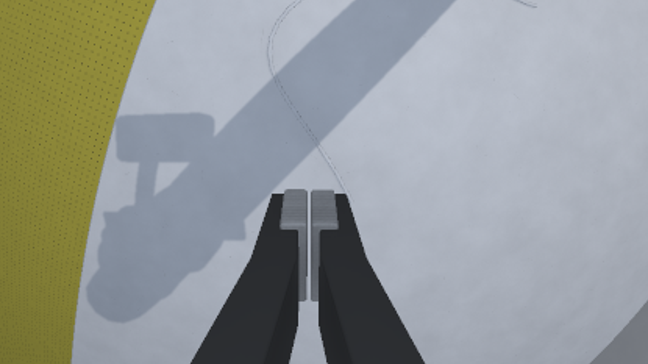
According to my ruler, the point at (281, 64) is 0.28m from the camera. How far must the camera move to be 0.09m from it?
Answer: 0.19m.
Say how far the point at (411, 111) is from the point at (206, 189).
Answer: 0.18m.
